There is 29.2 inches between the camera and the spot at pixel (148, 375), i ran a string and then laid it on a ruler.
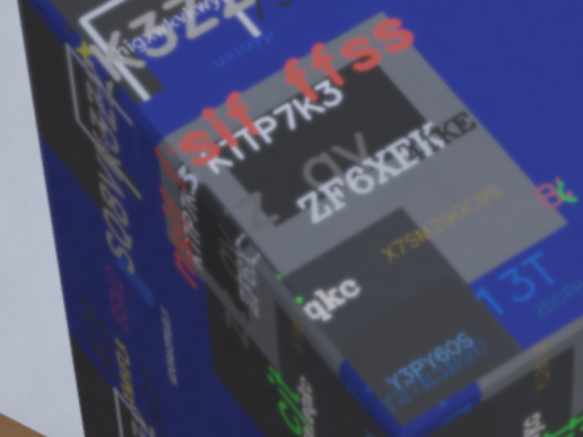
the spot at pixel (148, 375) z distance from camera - 29.2 inches
